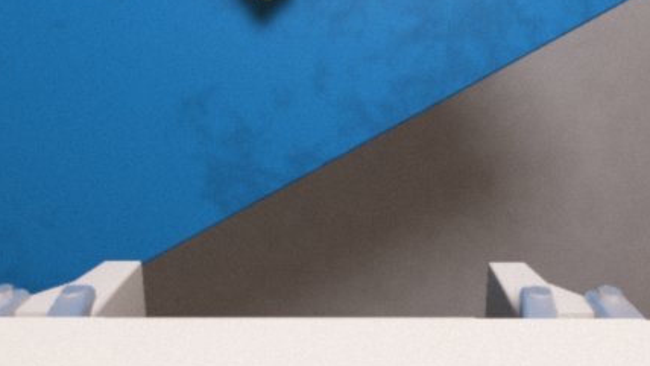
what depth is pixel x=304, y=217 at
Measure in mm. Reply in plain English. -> The camera is 1248 millimeters from pixel x=304, y=217.
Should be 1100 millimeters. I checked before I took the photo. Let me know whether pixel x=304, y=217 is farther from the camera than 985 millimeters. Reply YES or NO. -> YES
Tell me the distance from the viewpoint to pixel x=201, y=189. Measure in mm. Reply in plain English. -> 409 millimeters.
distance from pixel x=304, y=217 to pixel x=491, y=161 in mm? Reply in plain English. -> I get 389 millimeters.
